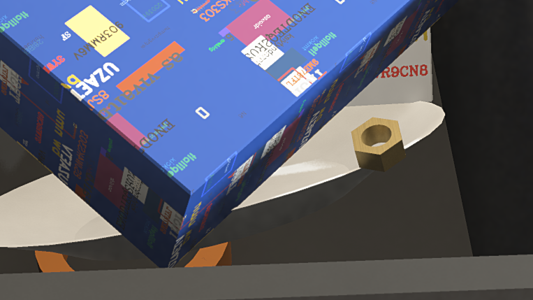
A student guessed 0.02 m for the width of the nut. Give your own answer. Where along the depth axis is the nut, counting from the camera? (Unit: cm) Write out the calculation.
Actual span ≈ 1.9 cm
Edges: (354, 150), (402, 139)
Span in the image = √((402 − 354)² + (150 − 139)²) = 49 px
Focal length ≈ 1190 px
Depth = focal length × actual span / span in the image = 1190 × 1.9 / 49 = 46.1 cm
